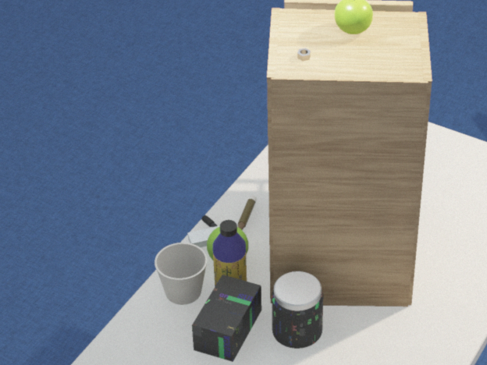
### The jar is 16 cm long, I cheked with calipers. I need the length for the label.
16 cm end to end.

